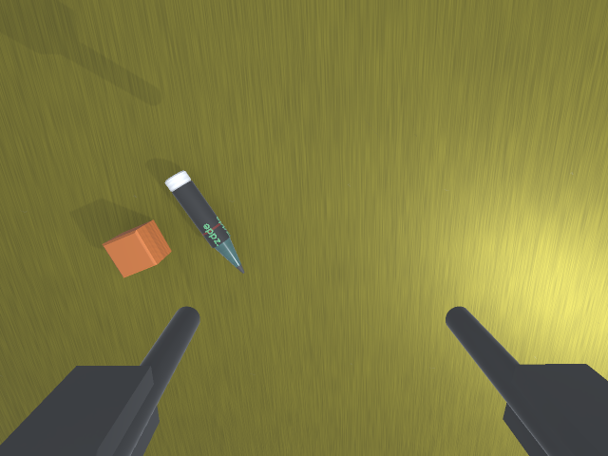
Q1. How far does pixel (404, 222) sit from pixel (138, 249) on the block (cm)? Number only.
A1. 19.2

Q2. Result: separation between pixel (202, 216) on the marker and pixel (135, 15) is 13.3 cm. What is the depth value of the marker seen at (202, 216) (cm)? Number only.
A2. 22.3

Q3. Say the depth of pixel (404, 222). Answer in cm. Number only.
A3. 23.9

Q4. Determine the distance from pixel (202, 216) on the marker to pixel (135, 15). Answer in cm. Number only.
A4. 13.3

